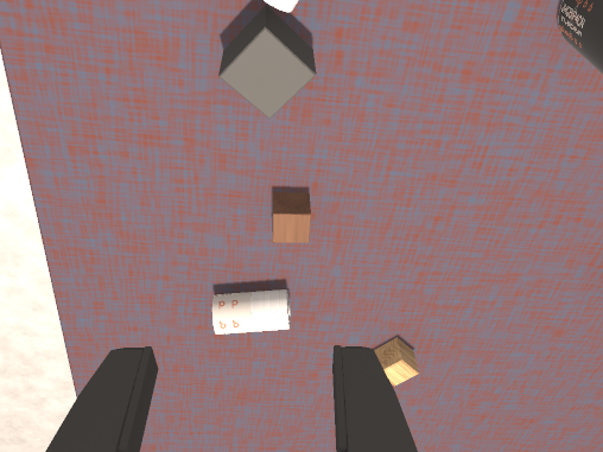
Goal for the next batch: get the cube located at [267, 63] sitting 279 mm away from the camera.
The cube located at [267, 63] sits 309 mm from the camera.
